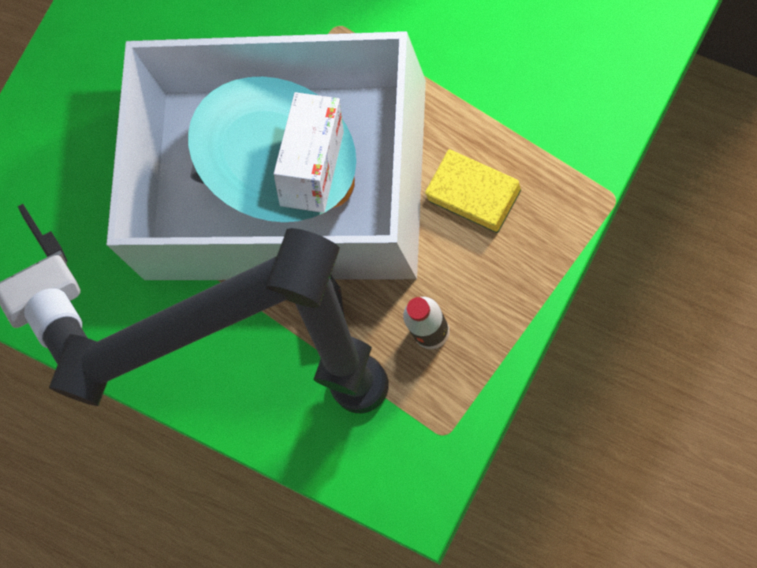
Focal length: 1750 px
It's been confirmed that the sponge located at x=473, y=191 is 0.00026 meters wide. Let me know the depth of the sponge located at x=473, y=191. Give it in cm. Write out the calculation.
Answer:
0.00026 meters can't be right, so I'll go by the picture.
Real size ~ 7.9 cm
Edge pixels: (461, 216), (484, 165)
Apparent size = sqrt((484 - 461)**2 + (216 - 165)**2) = 56 px
Depth = focal length * real size / apparent size = 1750 * 7.9 / 56 = 246.9 cm
